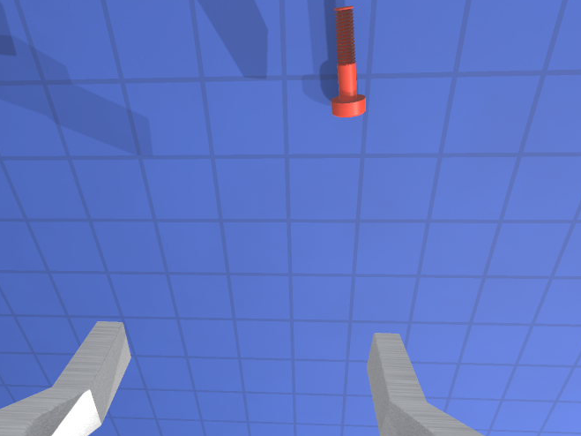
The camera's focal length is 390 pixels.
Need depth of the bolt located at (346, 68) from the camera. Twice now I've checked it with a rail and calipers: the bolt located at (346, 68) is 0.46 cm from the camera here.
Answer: That 0.46 cm doesn't fit this picture. I'd estimate 16.4 cm.
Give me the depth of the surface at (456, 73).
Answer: 17.4 cm
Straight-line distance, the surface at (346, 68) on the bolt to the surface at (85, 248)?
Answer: 17.9 cm
